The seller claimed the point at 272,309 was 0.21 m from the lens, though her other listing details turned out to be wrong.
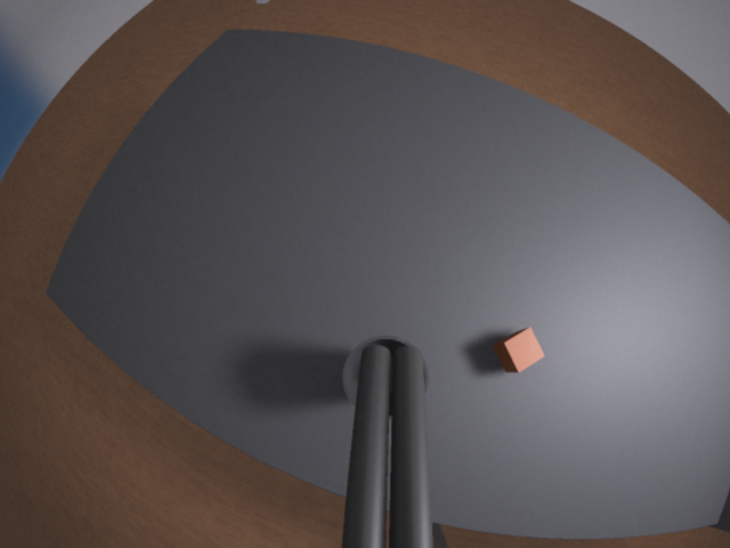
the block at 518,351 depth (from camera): 0.32 m
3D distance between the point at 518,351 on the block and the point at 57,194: 2.94 m
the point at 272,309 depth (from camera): 0.38 m
